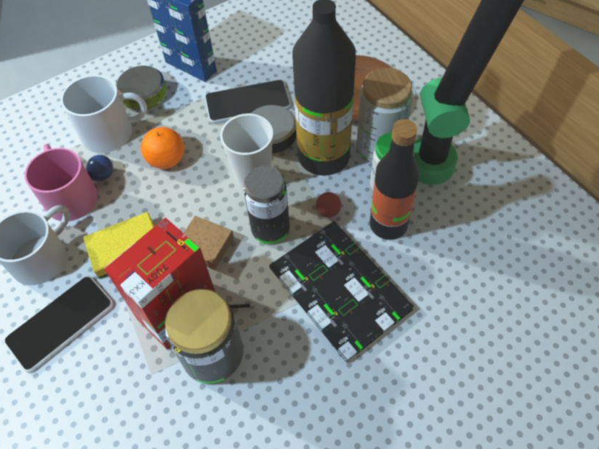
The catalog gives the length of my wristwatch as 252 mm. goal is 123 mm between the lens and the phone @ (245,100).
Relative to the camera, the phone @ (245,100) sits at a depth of 1093 mm.
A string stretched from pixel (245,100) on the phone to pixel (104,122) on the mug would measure 245 mm.
